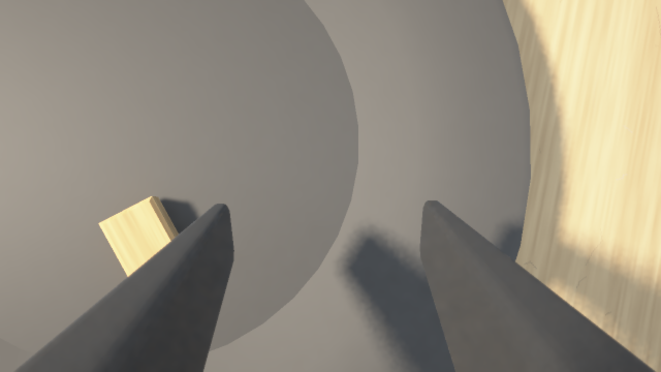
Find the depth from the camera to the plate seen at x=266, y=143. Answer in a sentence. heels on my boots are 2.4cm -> I'd say 15.7cm.
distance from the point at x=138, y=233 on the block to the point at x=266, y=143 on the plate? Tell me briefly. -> Just about 5.1cm.
